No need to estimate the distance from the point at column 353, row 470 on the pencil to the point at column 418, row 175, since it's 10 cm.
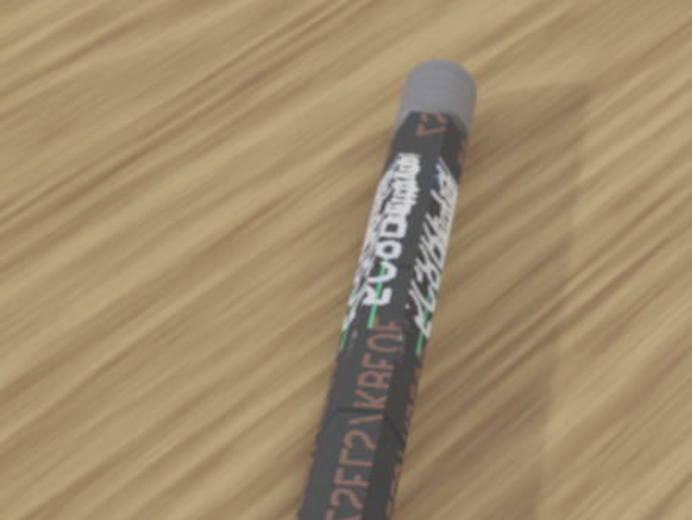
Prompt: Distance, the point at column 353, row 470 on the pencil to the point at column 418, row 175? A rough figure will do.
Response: From what you told me, 10 cm.

